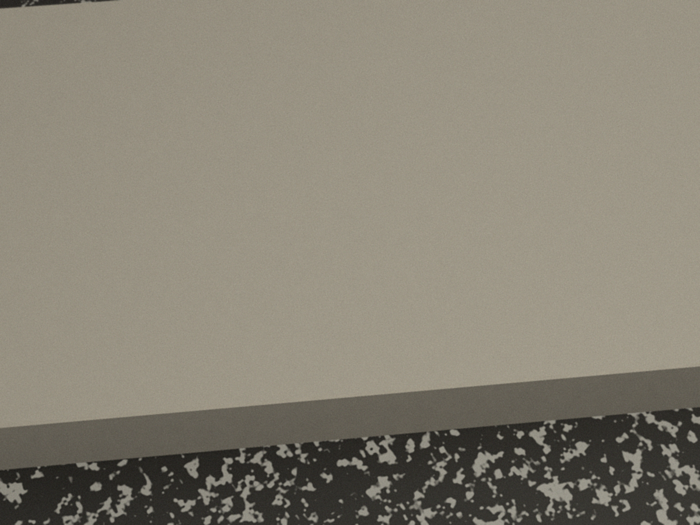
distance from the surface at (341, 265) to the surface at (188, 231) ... 4.7 centimetres
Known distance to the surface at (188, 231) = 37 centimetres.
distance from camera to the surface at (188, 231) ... 37 centimetres
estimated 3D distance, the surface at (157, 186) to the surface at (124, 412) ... 7.6 centimetres
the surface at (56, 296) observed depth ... 35.8 centimetres
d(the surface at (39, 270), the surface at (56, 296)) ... 1.1 centimetres
